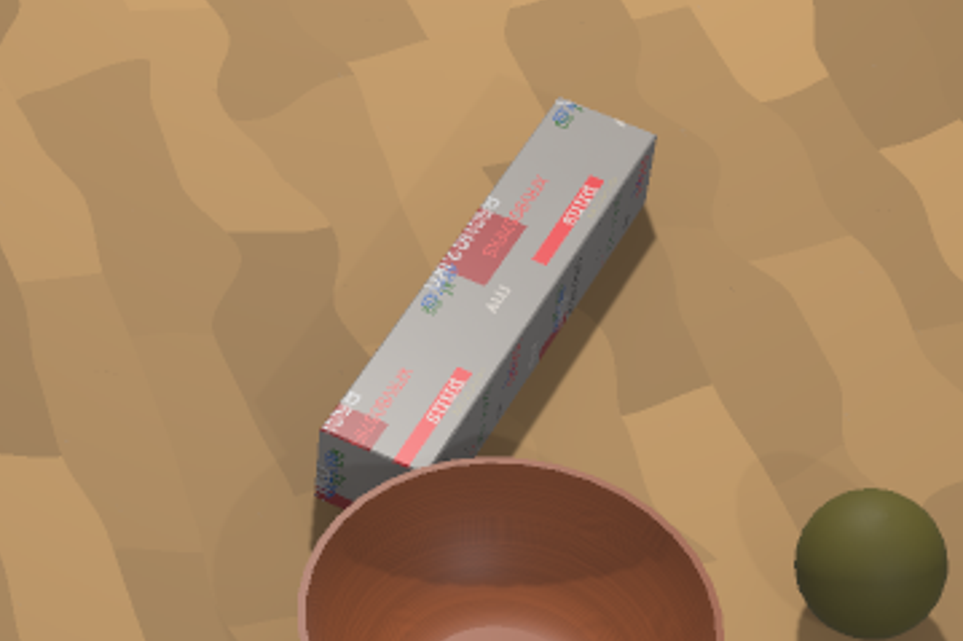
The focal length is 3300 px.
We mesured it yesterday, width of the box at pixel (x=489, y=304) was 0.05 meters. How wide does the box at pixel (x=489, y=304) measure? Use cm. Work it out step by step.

Physical span = 5.0 cm (from the question)
No estimate is needed, so the answer is 5.0 cm.
